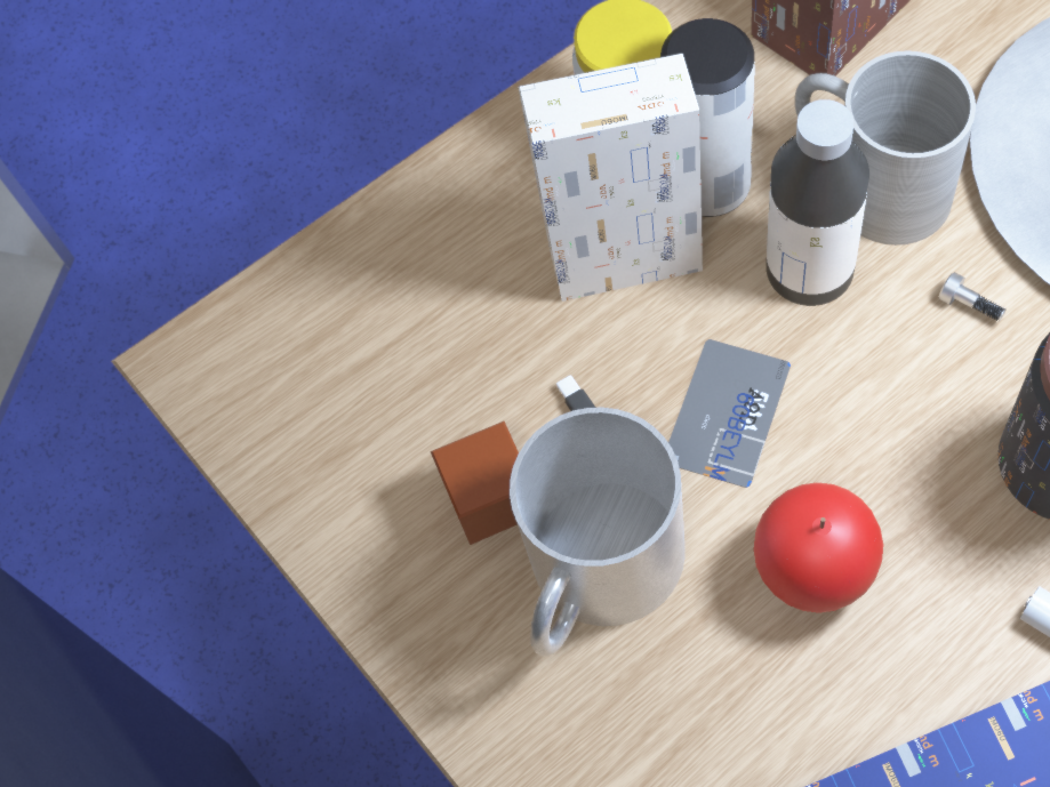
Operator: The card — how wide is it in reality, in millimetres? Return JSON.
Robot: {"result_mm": 53}
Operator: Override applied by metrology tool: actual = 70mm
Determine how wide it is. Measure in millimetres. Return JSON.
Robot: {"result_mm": 70}
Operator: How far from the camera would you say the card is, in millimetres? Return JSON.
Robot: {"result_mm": 1190}
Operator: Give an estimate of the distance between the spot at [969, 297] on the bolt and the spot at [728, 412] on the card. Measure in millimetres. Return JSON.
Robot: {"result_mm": 214}
